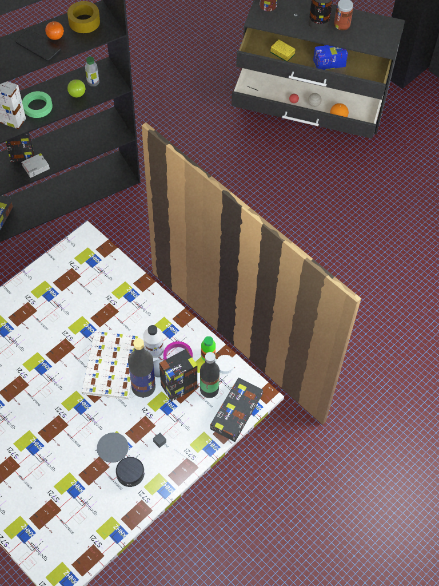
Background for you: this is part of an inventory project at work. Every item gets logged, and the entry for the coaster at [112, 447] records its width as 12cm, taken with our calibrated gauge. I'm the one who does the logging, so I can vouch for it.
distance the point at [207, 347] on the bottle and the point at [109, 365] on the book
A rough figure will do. around 40cm
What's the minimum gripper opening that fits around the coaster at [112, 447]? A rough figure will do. 12cm
